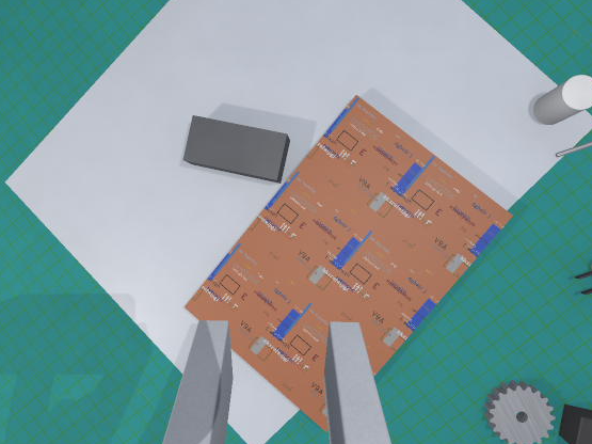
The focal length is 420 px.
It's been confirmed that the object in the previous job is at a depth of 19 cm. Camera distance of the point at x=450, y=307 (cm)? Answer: 35 cm
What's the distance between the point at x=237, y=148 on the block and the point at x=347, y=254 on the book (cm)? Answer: 12 cm
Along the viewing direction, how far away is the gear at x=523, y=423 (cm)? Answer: 33 cm
